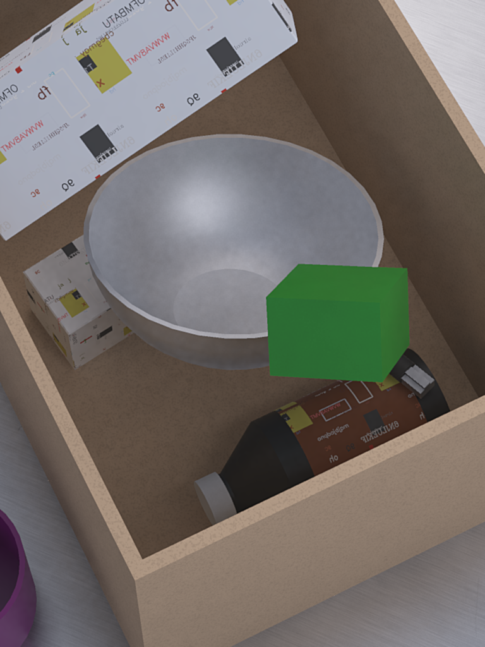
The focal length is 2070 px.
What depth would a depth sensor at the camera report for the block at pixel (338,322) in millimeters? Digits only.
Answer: 1024
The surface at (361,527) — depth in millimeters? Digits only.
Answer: 1091
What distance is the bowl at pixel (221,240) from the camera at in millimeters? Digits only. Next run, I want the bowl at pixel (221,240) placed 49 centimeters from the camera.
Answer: 1218
